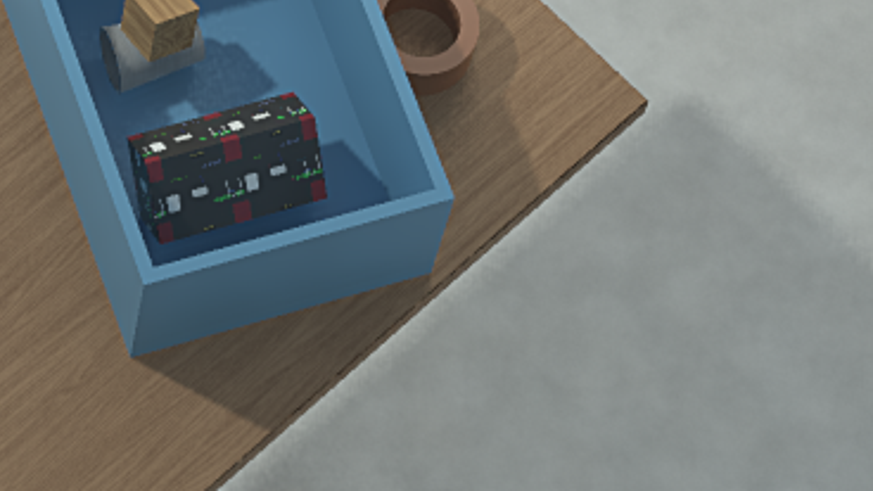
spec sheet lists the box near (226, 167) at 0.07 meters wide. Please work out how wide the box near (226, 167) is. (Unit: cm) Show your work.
Actual size ≈ 7.0 cm (your figure)
No estimate is needed, so the answer is 7.0 cm.
